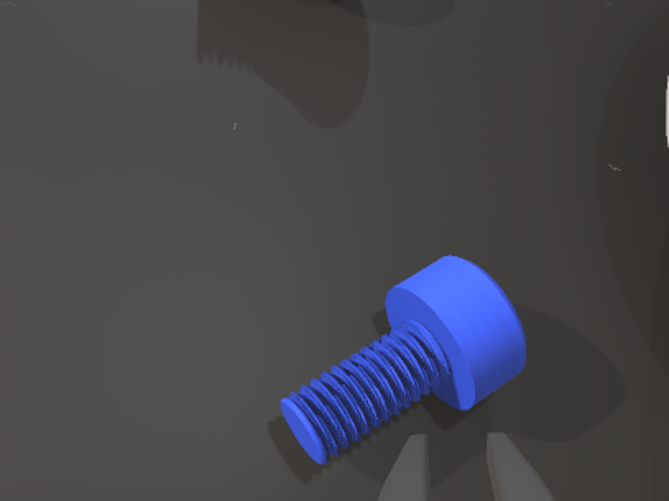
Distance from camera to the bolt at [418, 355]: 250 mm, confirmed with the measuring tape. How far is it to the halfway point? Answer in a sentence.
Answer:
Going by the figure you gave, it's 125 mm.
